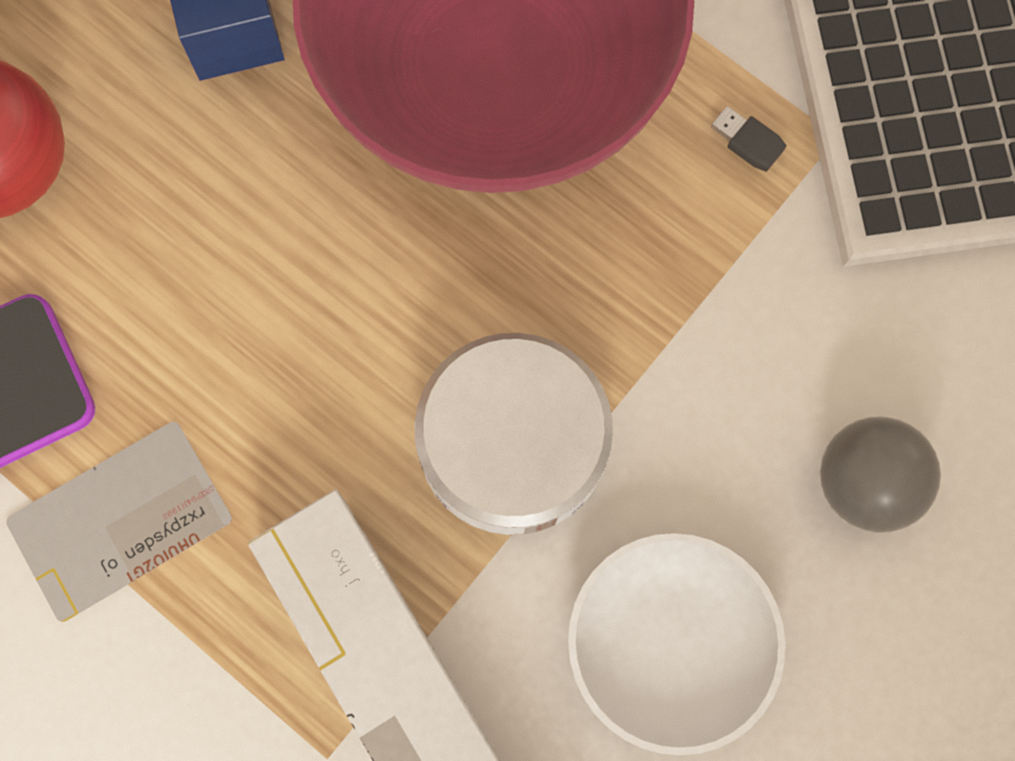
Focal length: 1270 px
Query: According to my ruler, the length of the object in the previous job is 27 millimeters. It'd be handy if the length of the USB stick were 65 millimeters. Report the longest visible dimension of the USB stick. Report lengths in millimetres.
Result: 34 millimeters
